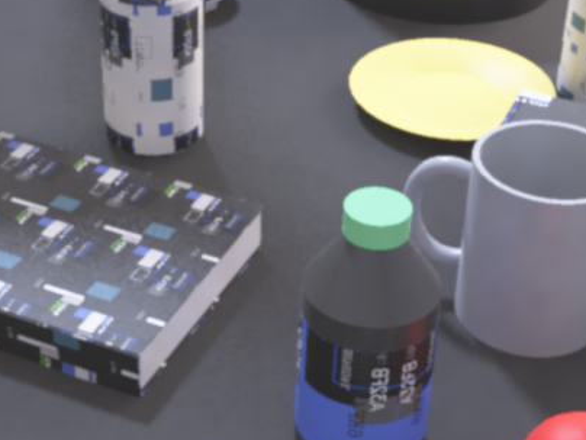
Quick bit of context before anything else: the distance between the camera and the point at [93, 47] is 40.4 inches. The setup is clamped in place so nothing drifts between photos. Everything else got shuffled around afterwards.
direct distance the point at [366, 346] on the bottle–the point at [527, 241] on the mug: 5.3 inches
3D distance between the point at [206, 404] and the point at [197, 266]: 3.3 inches
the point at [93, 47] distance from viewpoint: 40.4 inches
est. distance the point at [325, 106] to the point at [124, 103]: 6.2 inches
